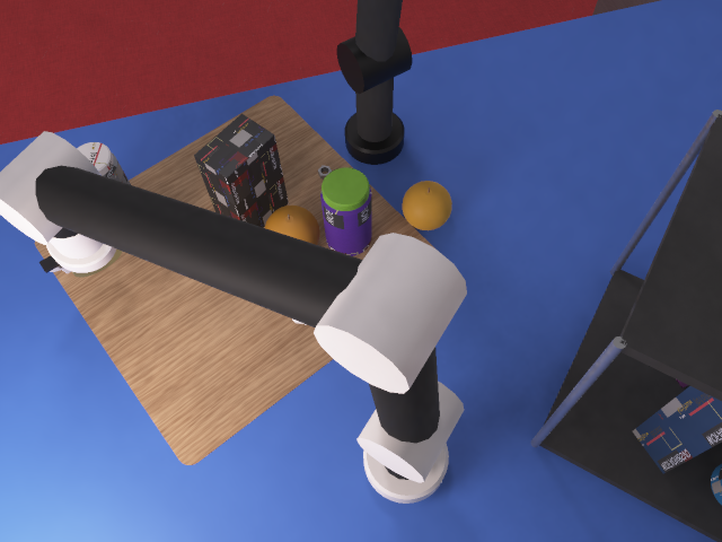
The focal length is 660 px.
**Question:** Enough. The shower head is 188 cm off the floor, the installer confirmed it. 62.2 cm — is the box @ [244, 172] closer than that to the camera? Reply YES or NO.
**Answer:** NO

